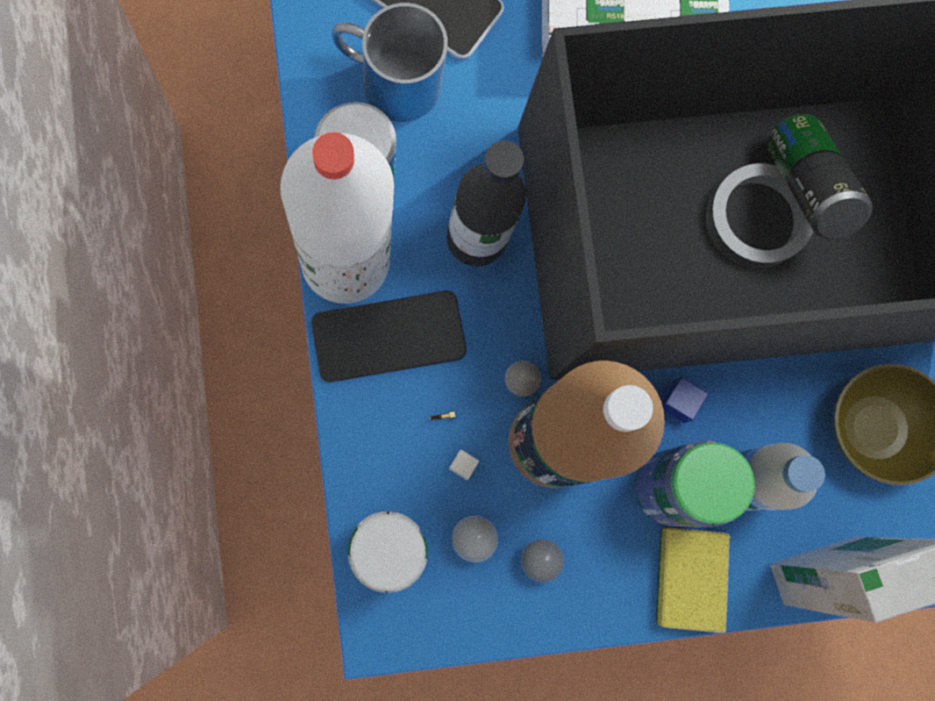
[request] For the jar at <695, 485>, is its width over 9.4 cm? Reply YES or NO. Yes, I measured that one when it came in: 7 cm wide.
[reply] NO
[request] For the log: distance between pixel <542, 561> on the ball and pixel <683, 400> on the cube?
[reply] roughly 20.2 cm
